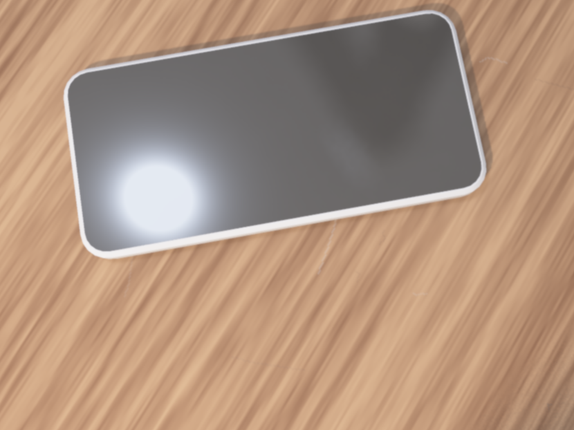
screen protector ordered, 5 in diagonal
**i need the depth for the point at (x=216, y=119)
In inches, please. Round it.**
approximately 9 in

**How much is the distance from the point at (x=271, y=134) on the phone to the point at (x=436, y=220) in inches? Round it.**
approximately 3 in

